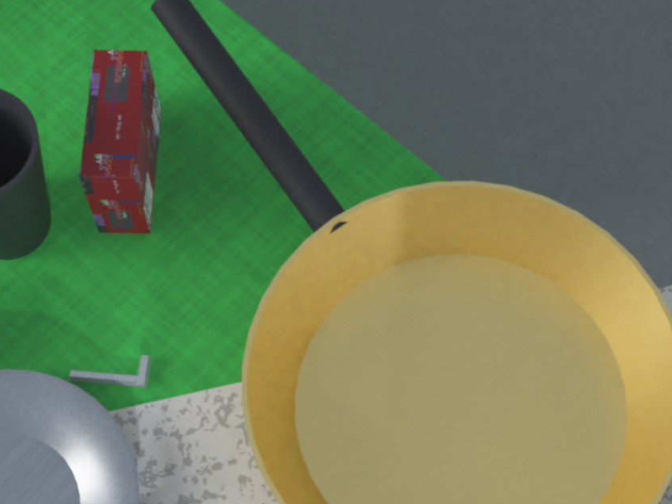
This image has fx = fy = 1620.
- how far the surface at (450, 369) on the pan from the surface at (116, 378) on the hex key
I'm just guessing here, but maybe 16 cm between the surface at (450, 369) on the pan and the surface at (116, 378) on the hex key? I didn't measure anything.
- ~18.9 cm
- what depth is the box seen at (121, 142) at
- ~90.1 cm
